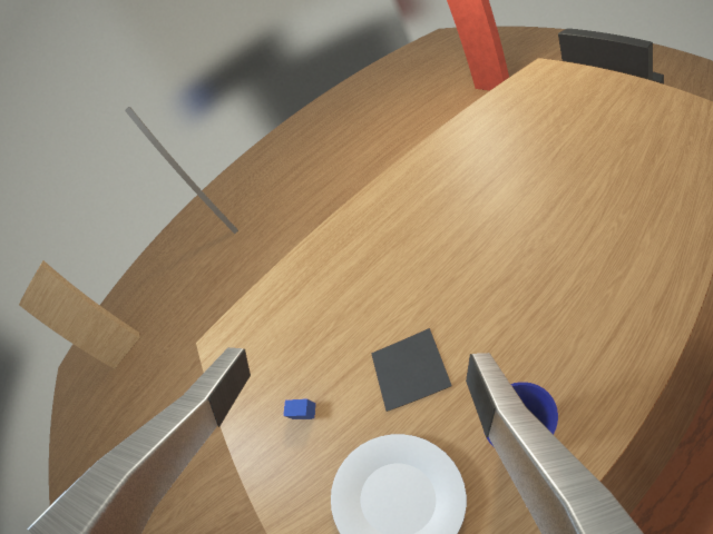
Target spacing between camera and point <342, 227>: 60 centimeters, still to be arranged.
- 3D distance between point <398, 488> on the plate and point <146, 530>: 220.6 centimeters
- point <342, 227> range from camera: 72.8 centimeters
